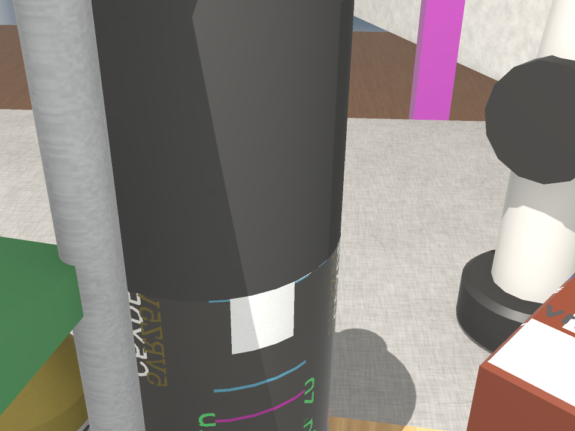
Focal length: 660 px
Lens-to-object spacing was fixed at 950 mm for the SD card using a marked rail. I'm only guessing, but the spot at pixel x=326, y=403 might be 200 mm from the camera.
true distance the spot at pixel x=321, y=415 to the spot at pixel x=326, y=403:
5 mm
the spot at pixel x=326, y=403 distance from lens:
241 mm
